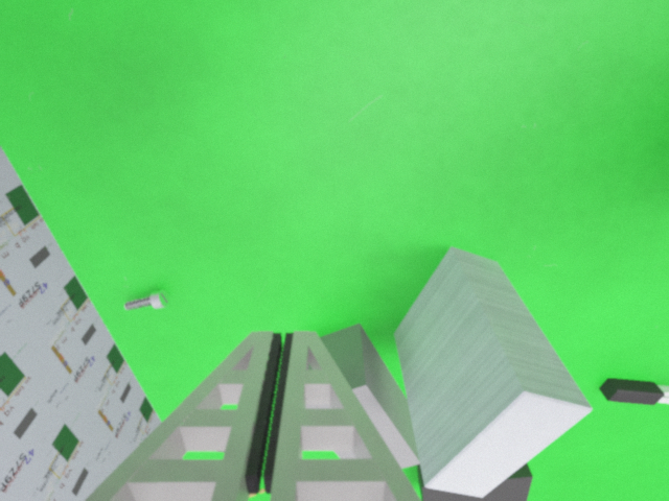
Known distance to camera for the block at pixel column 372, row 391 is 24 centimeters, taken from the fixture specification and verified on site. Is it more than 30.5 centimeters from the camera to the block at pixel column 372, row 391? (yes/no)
no
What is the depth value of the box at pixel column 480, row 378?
That's 17.8 centimeters.
